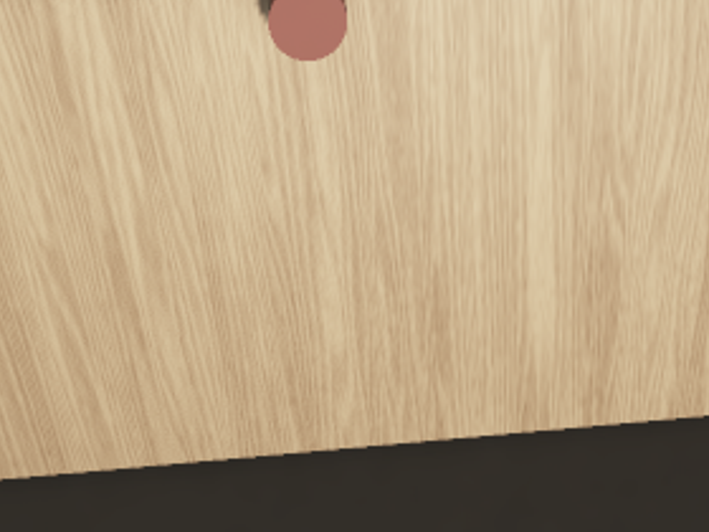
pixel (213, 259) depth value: 0.444 m
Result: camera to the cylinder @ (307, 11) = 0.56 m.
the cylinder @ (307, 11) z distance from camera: 0.56 m
